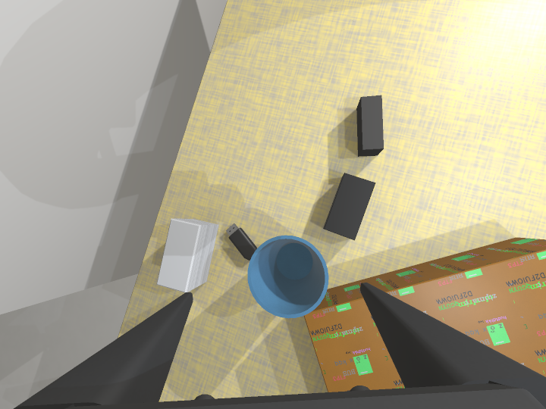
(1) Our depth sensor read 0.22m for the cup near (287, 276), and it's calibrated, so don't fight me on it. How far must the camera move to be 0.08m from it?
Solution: That would be 0.14m.
